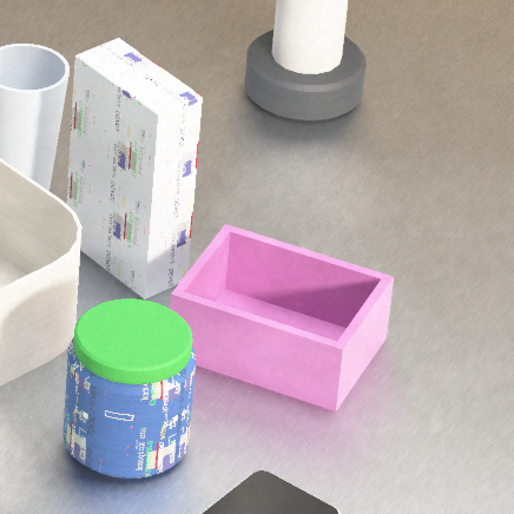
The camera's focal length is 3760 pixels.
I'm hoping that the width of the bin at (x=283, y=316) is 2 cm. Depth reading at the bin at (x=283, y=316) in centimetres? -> 280 cm
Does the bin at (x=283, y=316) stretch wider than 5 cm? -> Yes
